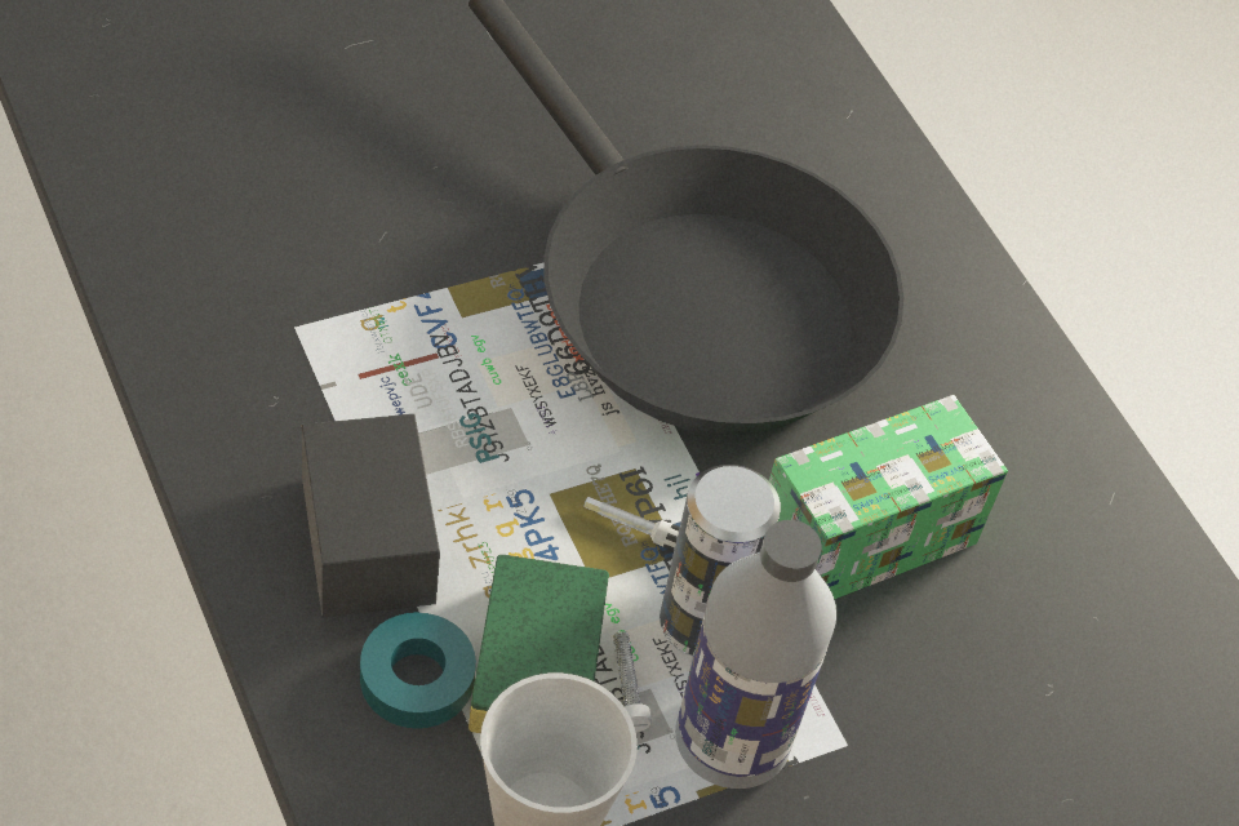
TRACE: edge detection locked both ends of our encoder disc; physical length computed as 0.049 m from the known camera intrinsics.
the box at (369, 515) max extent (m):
0.115
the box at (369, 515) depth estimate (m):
1.287
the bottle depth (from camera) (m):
1.158
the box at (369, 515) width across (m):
0.072
